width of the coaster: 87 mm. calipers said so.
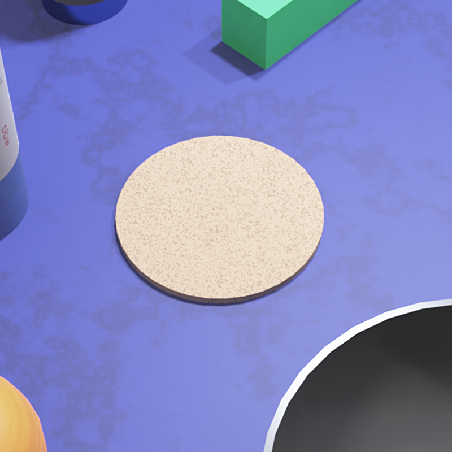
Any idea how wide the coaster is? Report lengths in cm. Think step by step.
Real span = 8.7 cm (your figure)
No estimate is needed, so the answer is 8.7 cm.
